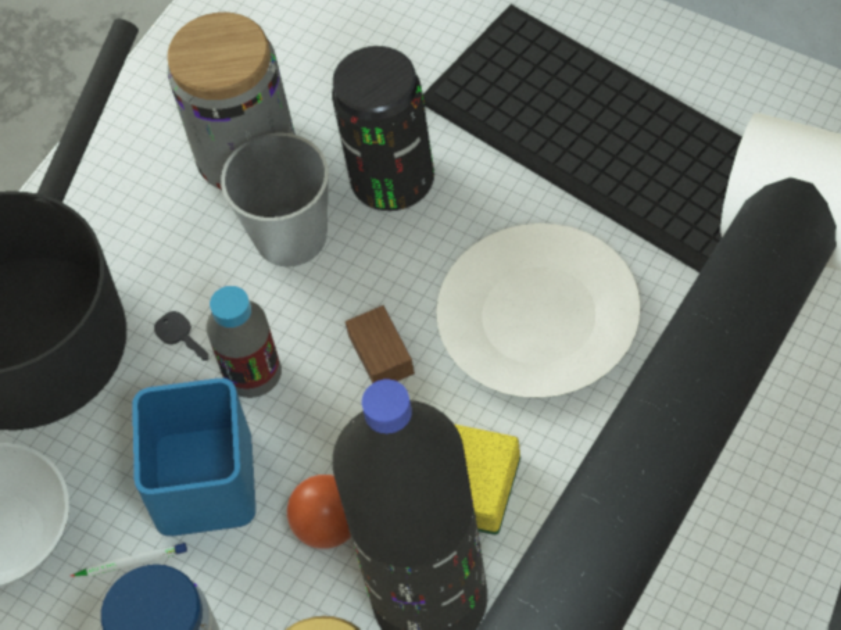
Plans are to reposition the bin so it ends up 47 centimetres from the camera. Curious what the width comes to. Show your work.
Depth ≈ 155.4 cm
Edges: (134, 465), (252, 449)
Span in the image = √((252 - 134)² + (465 - 449)²) = 119 px
Focal length ≈ 2040 px
Actual span = depth × span in the image / focal length = 155.4 × 119 / 2040 = 9.1 cm
